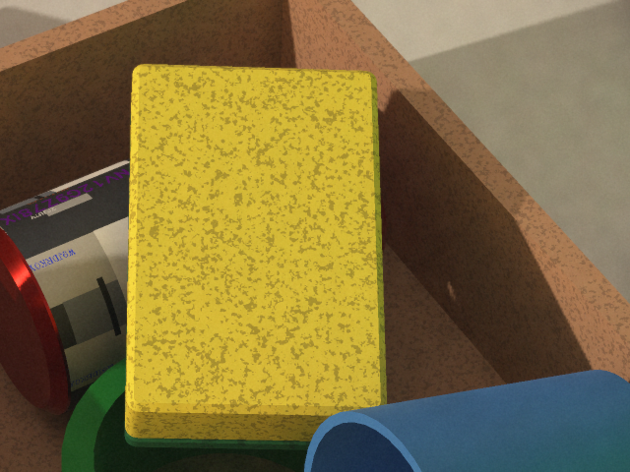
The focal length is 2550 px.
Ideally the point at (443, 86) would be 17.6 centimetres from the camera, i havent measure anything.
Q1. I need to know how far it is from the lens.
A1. 92.4 centimetres

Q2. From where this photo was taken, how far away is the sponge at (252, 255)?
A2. 73.7 centimetres

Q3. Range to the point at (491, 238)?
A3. 79.5 centimetres

